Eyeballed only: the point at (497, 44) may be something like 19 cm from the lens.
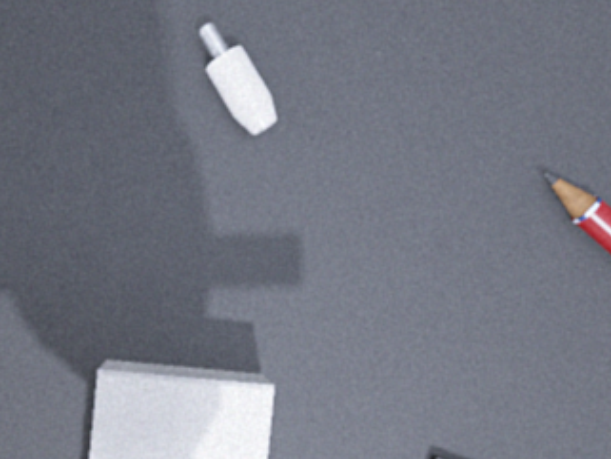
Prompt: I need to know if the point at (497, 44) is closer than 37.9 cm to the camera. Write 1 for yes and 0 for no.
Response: 1

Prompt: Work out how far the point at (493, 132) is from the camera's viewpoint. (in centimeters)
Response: 24.6 cm

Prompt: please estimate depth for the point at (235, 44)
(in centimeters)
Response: 23.4 cm

